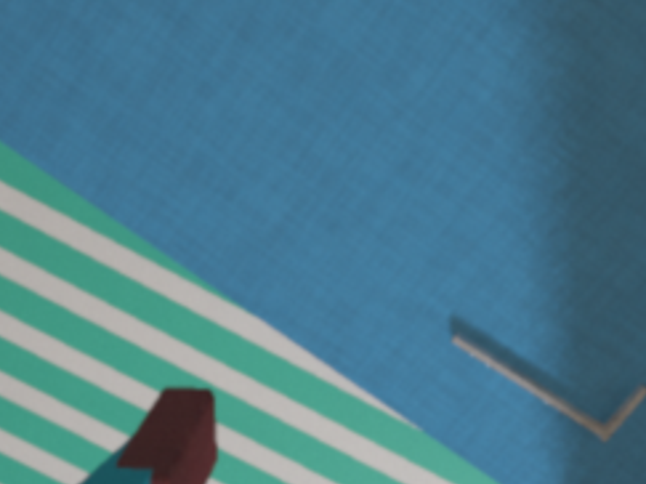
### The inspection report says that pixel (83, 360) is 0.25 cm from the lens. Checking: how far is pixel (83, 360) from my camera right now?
About 0.25 m, going by the photo. Is 0.25 cm a typo?

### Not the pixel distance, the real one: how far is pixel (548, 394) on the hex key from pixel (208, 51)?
about 0.11 m

